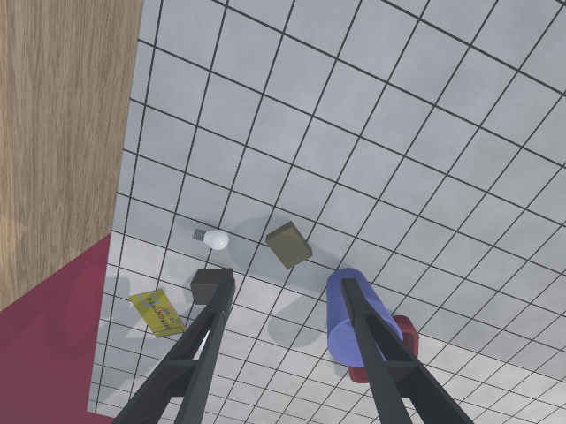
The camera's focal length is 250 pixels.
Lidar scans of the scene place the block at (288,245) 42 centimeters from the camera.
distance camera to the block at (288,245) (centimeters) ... 42
